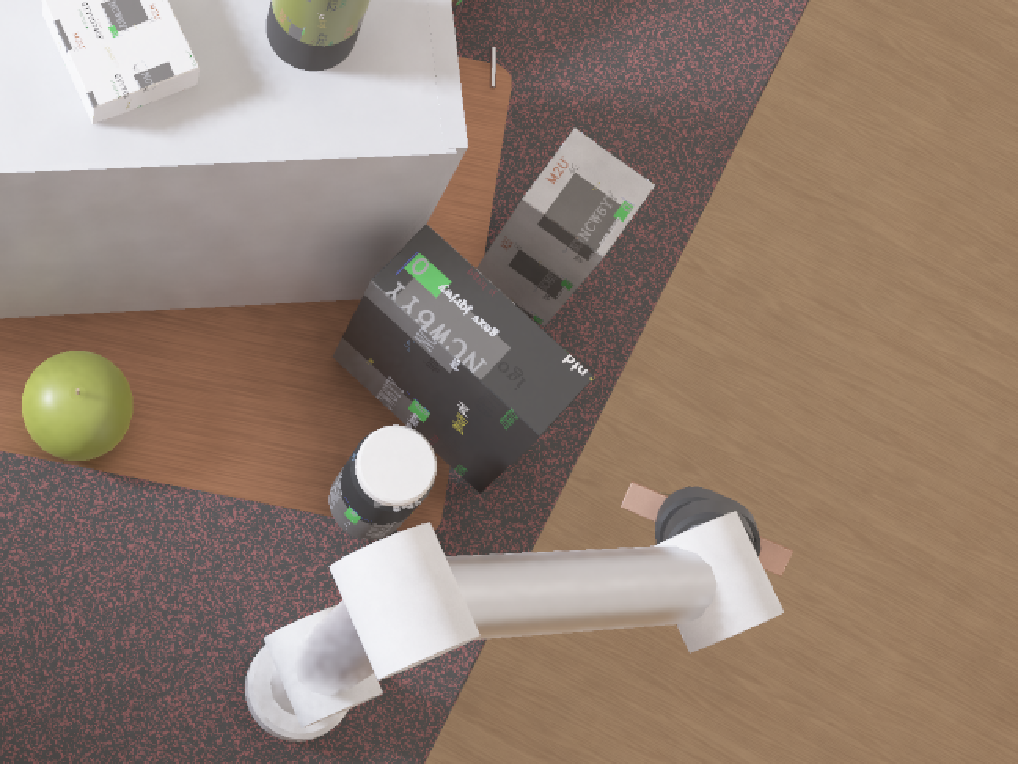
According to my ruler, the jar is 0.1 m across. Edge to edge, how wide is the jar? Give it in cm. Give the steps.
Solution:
Real size ≈ 10.0 cm (given)
No estimate is needed, so the answer is 10.0 cm.
